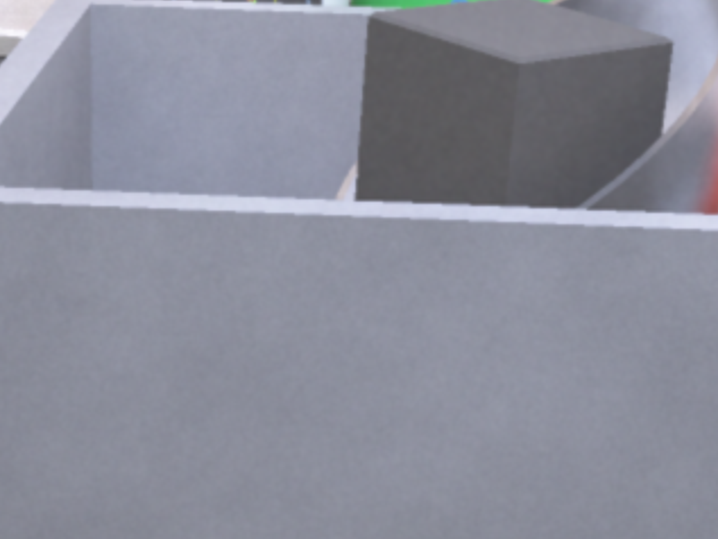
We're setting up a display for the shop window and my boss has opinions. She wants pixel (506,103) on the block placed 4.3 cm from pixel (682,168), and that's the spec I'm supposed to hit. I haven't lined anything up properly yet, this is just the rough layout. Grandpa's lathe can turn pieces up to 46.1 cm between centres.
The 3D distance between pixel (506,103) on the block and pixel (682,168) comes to 3.8 cm.
